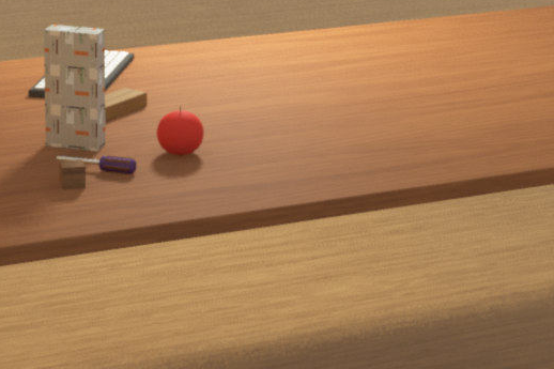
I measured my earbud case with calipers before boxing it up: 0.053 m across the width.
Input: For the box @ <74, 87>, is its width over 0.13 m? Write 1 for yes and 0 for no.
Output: 0
